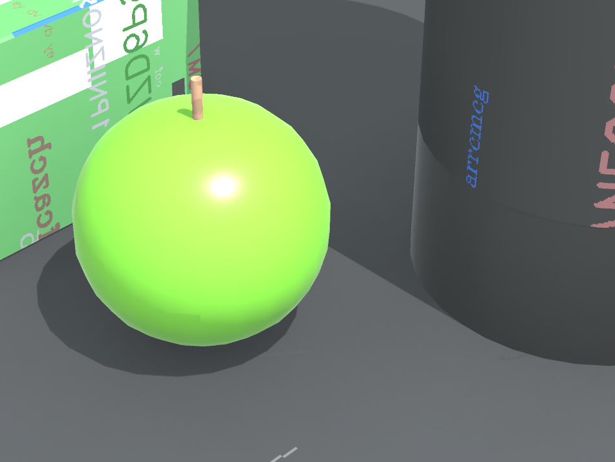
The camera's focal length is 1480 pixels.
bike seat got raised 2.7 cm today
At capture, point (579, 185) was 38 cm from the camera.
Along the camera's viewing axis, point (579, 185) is 38 cm out.
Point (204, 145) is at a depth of 38 cm.
